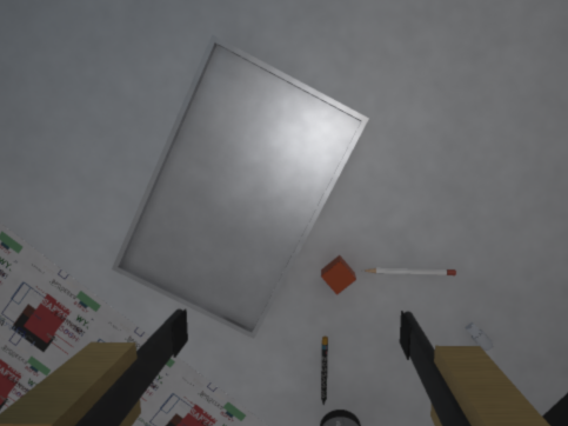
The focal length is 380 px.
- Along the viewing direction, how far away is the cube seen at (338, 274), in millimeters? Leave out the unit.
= 431
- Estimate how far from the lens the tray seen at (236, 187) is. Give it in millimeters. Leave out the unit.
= 458
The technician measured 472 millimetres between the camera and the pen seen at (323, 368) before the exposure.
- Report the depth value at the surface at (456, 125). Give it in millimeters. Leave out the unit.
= 421
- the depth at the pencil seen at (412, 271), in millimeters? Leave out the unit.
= 442
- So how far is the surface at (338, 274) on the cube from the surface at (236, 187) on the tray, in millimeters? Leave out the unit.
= 158
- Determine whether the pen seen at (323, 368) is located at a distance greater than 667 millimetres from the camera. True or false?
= false
